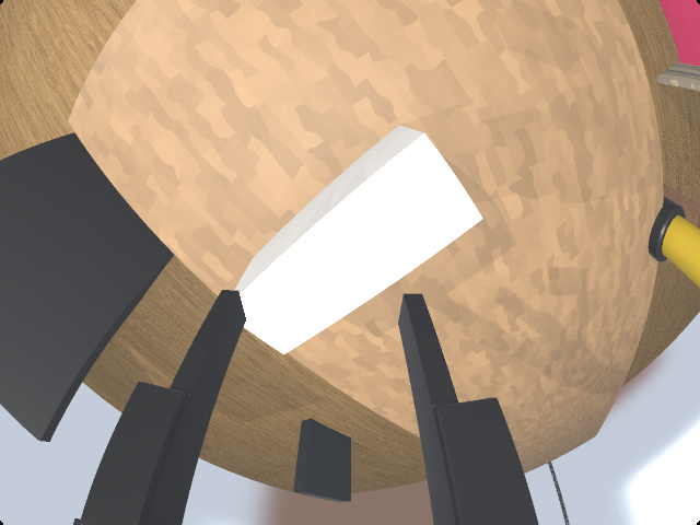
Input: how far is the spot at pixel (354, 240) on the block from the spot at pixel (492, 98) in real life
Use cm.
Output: approx. 14.9 cm
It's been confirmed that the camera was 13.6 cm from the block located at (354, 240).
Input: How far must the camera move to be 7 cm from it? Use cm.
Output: 6.6 cm
